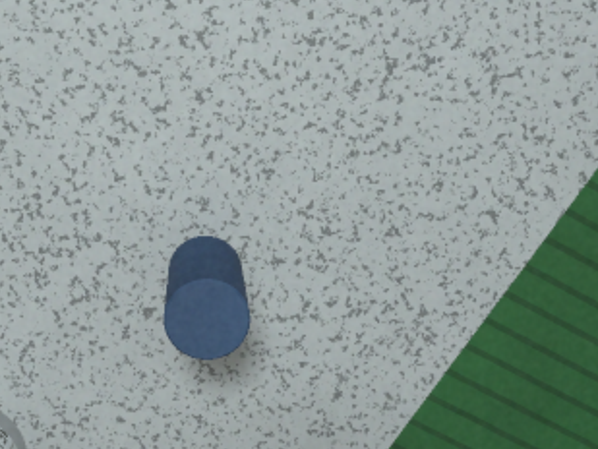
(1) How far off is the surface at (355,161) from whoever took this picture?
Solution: 45.7 cm
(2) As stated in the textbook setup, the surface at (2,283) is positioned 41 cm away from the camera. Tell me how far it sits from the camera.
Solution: 41 cm
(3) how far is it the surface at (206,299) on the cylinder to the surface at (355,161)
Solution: 11.5 cm
